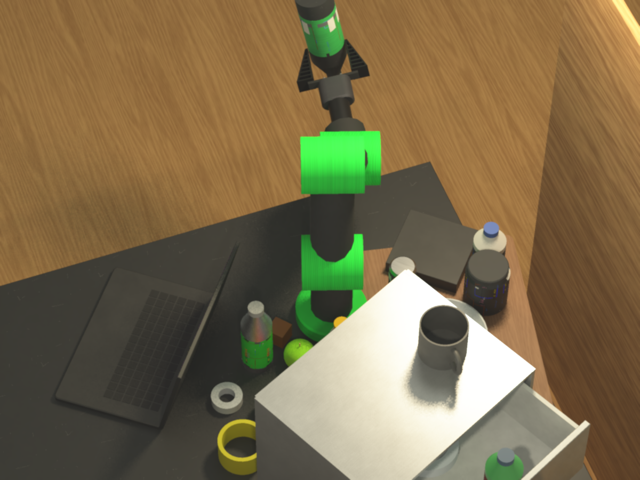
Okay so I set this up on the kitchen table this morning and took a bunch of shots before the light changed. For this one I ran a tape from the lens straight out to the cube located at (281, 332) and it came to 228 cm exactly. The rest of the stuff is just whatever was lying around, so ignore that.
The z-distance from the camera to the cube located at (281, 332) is 228 cm.
